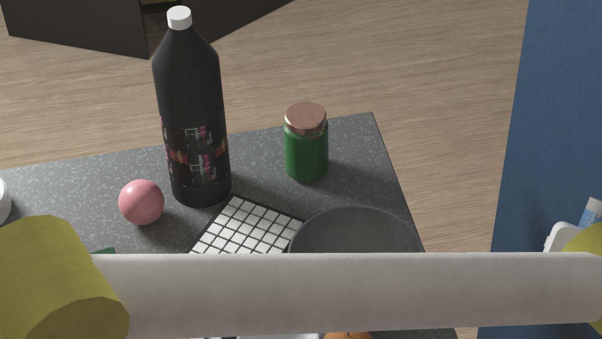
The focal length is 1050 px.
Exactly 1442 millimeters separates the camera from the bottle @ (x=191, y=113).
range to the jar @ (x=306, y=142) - 1540 millimeters
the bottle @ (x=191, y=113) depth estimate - 1442 millimeters
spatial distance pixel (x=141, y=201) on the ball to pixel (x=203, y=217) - 103 millimeters
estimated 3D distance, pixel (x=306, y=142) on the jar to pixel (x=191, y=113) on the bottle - 189 millimeters
